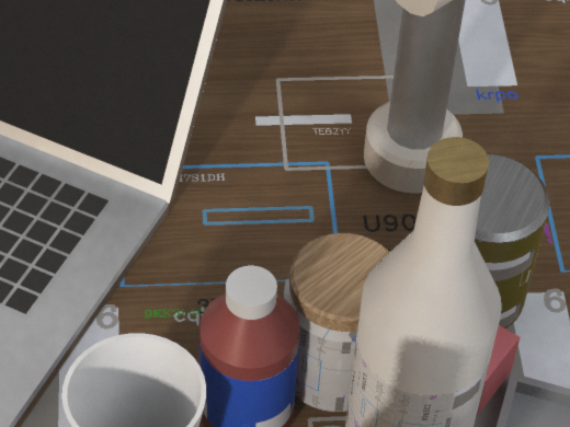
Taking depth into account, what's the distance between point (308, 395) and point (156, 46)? Around 26.8 cm.
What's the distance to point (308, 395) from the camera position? Around 101.3 cm.
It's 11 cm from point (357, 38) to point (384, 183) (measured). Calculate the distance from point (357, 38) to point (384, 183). 11 cm.
